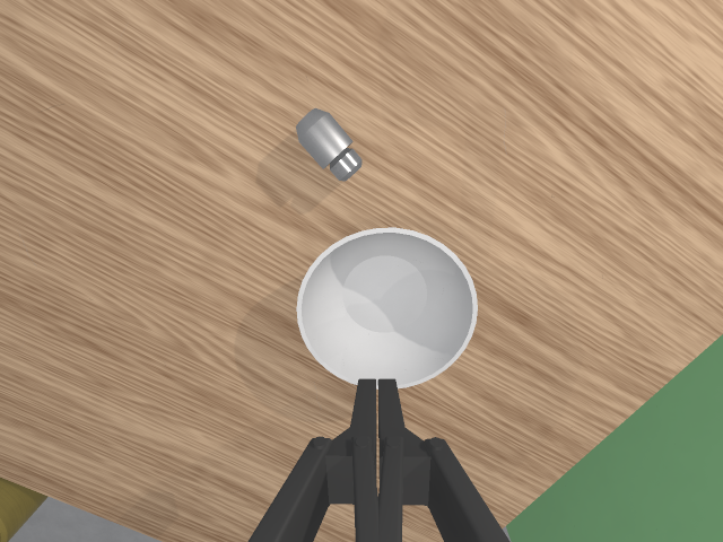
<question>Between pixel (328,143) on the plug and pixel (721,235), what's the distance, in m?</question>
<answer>0.265 m</answer>
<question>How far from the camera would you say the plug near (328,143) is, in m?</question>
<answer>0.203 m</answer>
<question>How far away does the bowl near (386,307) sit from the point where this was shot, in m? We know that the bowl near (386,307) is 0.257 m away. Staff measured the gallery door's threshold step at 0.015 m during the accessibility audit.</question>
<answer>0.257 m</answer>
